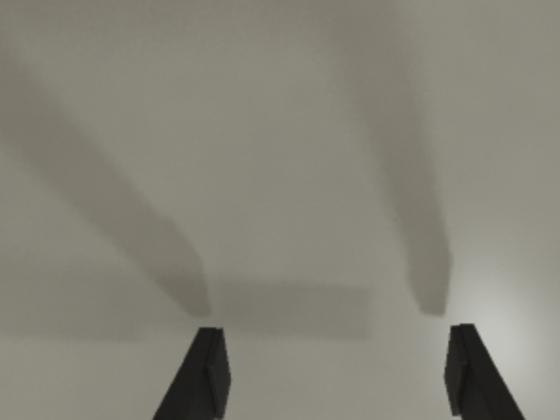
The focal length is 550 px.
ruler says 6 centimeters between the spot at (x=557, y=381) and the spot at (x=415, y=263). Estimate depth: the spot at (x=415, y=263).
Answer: 13 centimeters.
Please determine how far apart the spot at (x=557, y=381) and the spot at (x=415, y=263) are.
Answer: 6 centimeters.
